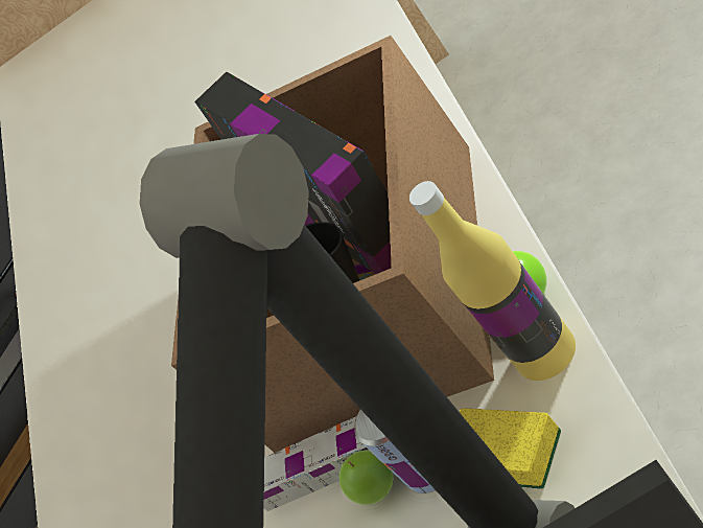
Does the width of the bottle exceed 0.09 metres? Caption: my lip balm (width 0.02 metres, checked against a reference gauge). no
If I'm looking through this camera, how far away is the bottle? ~1.29 metres
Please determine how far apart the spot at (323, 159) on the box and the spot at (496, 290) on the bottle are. ~0.25 metres
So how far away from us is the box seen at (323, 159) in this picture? ~1.38 metres
